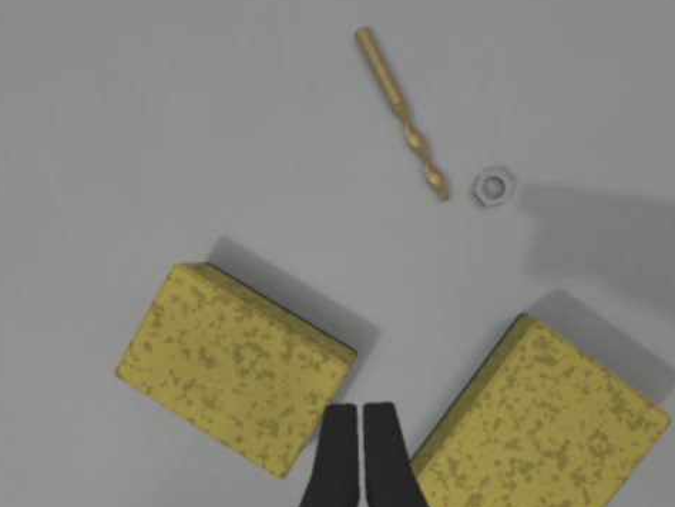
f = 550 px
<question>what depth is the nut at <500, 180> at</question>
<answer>259 millimeters</answer>
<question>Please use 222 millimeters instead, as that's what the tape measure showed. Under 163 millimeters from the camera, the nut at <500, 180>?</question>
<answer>nope</answer>
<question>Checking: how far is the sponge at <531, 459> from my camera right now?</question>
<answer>194 millimeters</answer>
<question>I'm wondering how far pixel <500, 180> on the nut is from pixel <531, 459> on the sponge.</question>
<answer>107 millimeters</answer>
